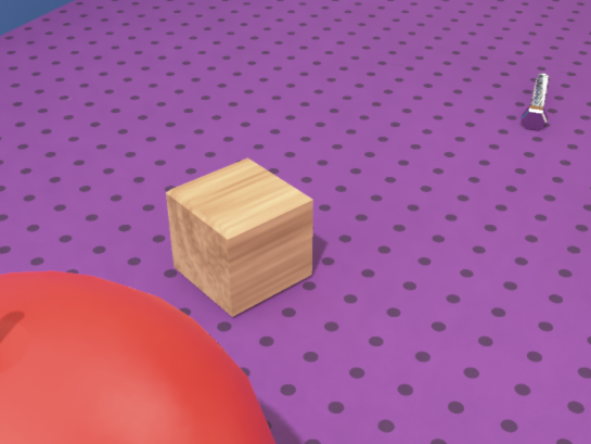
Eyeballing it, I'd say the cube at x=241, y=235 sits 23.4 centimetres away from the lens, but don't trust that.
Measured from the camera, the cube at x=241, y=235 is 19.1 centimetres away.
